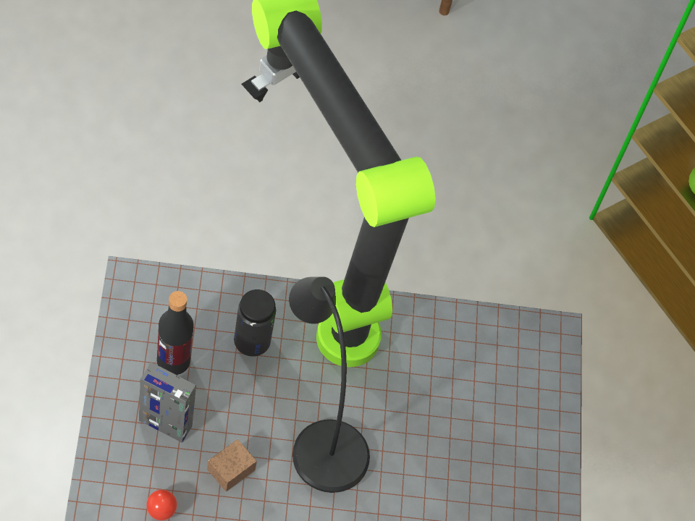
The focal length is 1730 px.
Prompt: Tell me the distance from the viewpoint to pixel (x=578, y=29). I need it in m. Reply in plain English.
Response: Relative to the camera, pixel (x=578, y=29) sits at a depth of 4.68 m.

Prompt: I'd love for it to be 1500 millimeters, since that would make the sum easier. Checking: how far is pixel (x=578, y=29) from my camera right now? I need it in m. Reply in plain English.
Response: The range from the camera to pixel (x=578, y=29) is 4.68 m.

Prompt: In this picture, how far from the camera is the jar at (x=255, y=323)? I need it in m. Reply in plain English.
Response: Measured from the camera, the jar at (x=255, y=323) is 3.01 m away.

